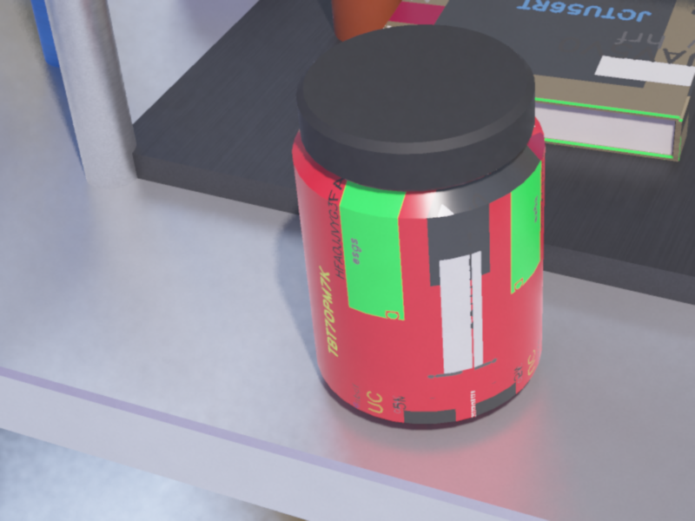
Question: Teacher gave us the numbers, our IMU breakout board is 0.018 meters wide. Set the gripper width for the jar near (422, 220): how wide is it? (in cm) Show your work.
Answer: Depth ≈ 38.5 cm
Edge pixels: (301, 224), (543, 224)
Size in the image = 543 - 301 = 242 px
Focal length ≈ 1400 px
Real size = depth × size in the image / focal length = 38.5 × 242 / 1400 = 6.7 cm
